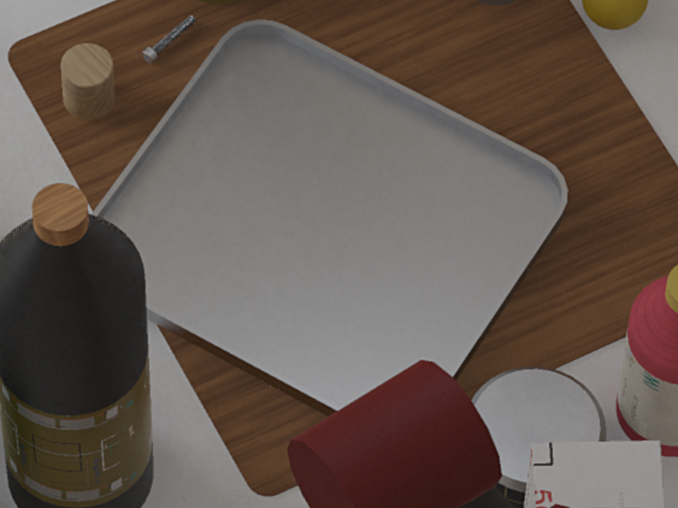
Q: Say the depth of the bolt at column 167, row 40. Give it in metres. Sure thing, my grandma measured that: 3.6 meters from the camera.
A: 3.6 meters
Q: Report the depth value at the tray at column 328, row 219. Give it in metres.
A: 3.52 meters
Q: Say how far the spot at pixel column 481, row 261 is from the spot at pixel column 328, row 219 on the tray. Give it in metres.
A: 0.13 meters
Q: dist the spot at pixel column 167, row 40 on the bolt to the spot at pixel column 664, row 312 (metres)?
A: 0.56 meters
